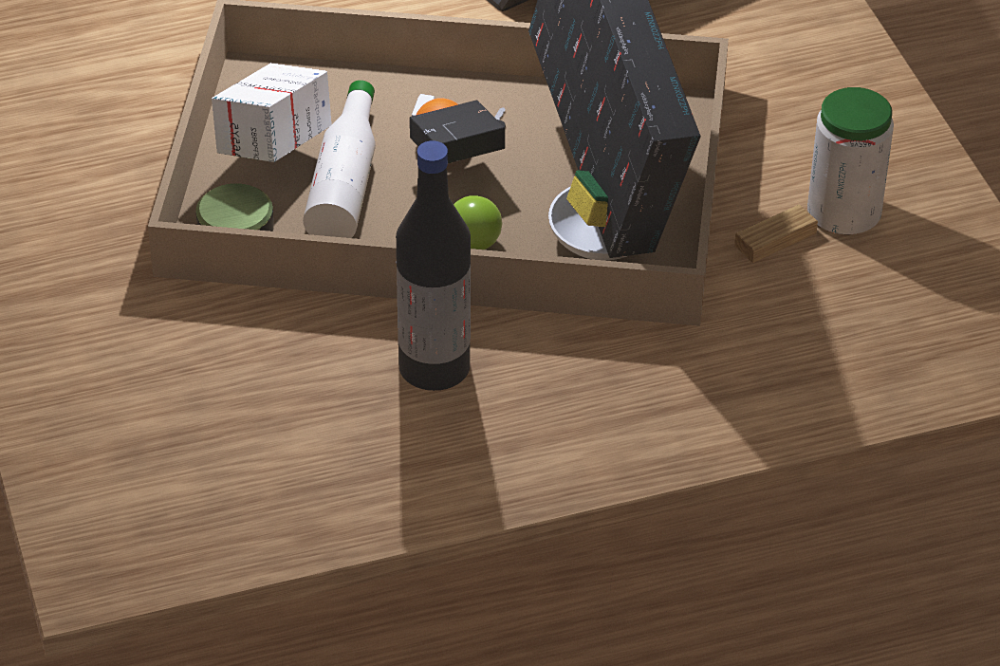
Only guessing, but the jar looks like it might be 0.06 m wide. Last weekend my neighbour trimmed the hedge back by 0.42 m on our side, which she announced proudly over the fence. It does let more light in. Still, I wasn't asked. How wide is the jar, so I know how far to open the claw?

0.08 m.

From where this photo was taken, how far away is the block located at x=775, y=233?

3.17 m.

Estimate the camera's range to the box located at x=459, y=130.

3.2 m.

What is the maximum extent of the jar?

0.17 m.

